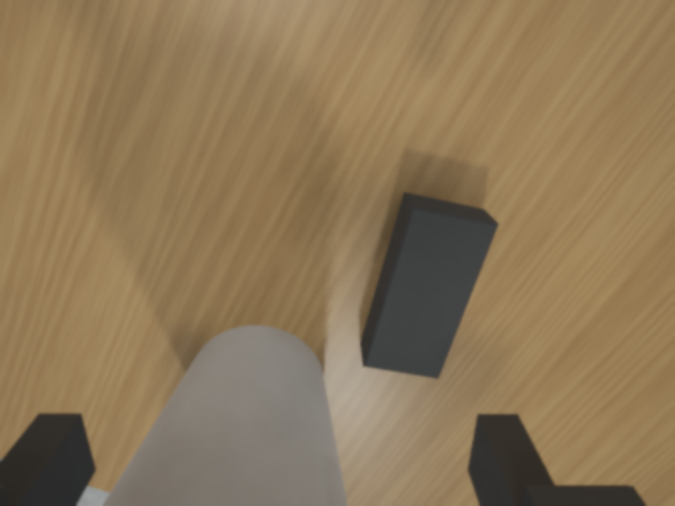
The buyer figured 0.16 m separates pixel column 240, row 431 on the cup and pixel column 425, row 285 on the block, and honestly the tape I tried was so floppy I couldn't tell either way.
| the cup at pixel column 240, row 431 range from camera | 0.14 m. |
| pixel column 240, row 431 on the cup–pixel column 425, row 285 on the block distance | 0.08 m. |
